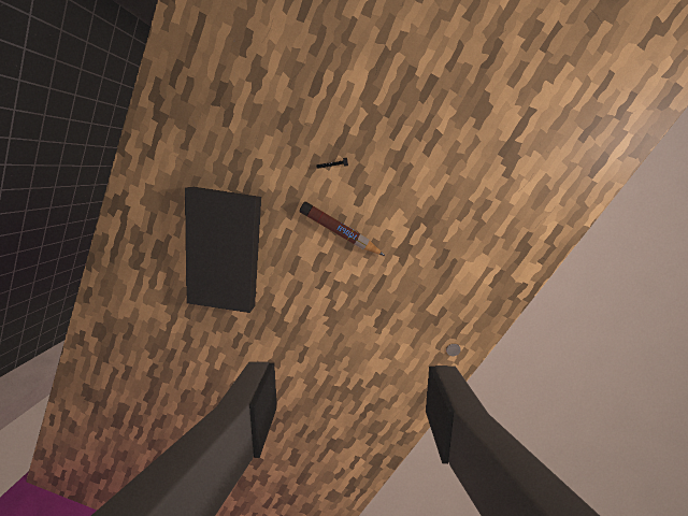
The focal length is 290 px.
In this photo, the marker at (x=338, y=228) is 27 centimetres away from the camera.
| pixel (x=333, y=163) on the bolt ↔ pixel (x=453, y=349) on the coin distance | 22.5 centimetres |
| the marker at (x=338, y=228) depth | 27 centimetres |
